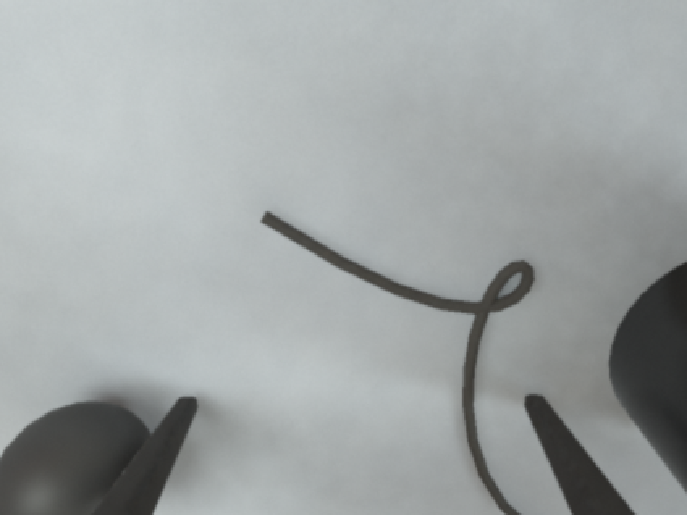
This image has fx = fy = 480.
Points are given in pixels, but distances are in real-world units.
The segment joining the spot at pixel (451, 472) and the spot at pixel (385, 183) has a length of 10 cm.
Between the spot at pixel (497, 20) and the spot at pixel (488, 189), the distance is 4 cm.
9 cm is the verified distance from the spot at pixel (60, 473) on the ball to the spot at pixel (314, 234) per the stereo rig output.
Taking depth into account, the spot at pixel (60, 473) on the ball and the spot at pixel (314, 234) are 9 cm apart.
